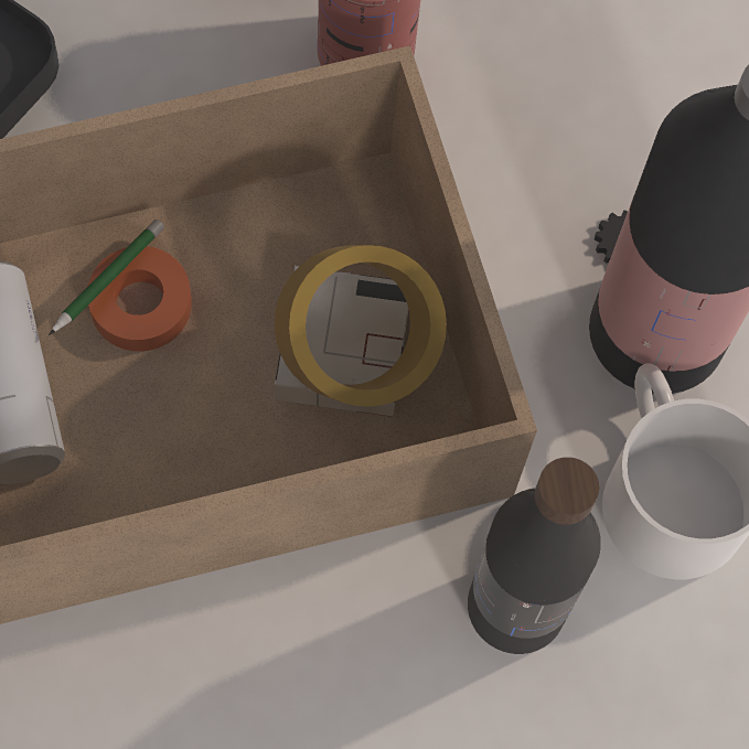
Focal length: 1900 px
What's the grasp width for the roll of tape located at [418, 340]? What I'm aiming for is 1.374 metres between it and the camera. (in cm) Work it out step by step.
Distance ≈ 113.3 cm
Endpoints: (275, 325), (446, 325)
Span in pixels = 446 - 275 = 171 px
Physical span = distance × span in pixels / focal length = 113.3 × 171 / 1900 = 10.2 cm
